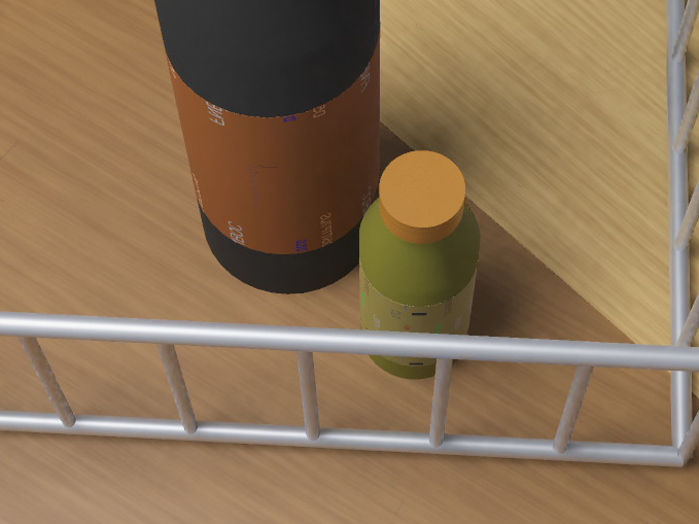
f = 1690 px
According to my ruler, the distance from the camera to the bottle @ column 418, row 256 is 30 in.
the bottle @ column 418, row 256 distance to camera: 30 in
